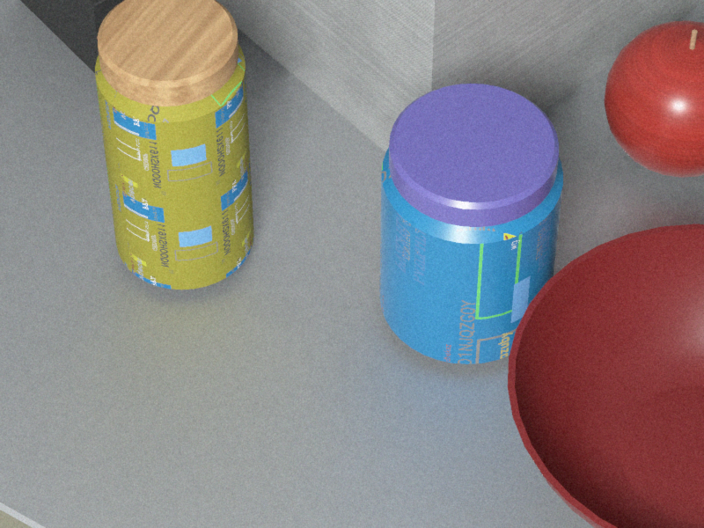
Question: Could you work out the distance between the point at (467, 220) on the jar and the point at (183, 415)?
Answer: approximately 6.2 inches

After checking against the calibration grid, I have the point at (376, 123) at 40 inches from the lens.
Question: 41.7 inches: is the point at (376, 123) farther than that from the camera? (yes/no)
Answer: no

